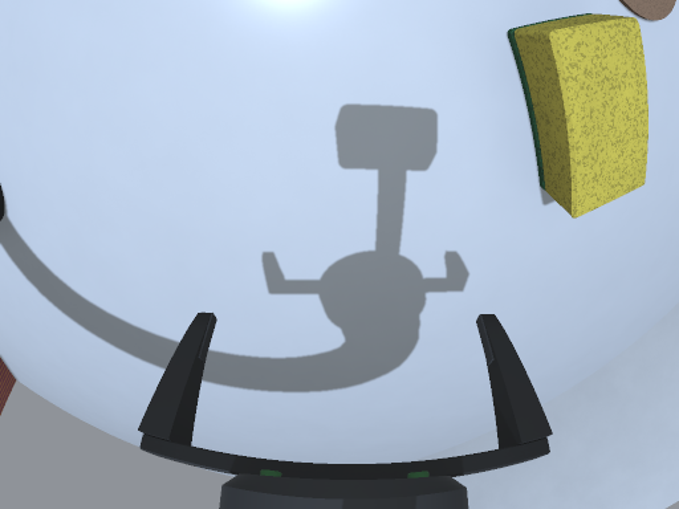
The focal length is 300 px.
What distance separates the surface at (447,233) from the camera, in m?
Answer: 0.179
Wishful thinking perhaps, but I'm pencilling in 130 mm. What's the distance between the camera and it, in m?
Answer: 0.179
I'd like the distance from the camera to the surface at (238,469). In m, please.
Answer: 0.067
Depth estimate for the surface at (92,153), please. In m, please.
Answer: 0.136
